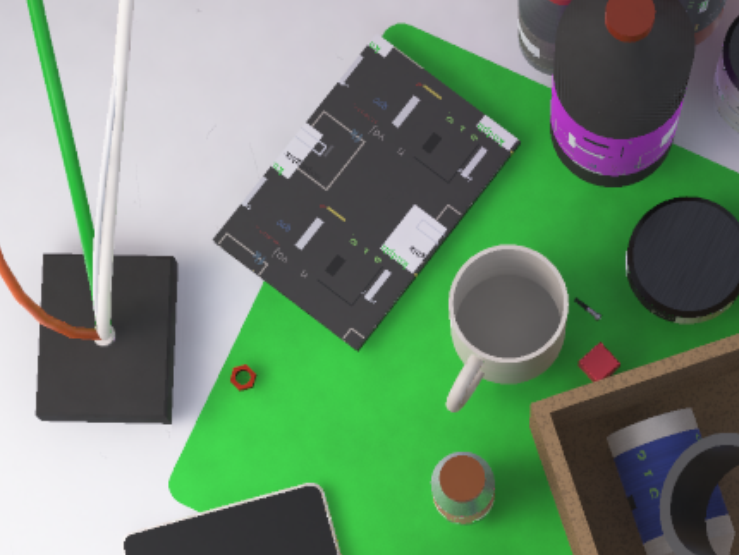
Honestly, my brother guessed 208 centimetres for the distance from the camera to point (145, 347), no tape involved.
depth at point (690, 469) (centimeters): 201
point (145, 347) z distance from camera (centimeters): 211
